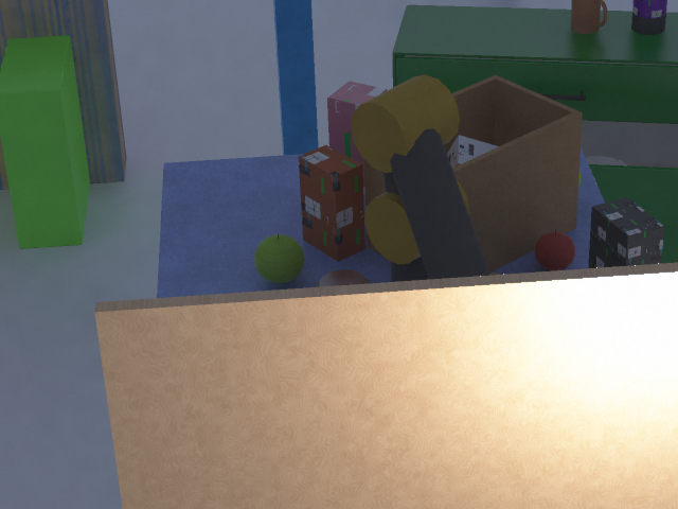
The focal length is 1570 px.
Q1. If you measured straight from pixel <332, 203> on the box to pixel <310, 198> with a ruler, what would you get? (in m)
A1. 0.06 metres

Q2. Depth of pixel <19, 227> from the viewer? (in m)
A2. 4.24 metres

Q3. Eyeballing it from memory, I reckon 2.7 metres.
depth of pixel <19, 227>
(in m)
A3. 4.24 metres

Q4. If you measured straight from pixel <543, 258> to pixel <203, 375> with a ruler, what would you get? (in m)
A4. 0.89 metres

